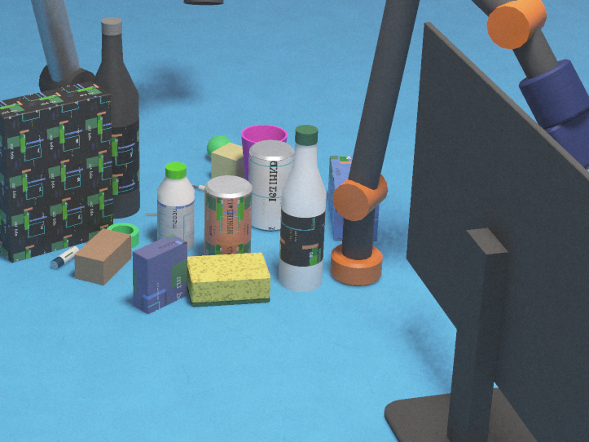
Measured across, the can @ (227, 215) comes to 6 cm.
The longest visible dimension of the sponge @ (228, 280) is 11 cm.
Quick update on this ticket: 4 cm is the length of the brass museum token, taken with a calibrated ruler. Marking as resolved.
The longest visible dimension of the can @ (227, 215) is 11 cm.
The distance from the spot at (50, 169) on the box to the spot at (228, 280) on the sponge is 30 cm.
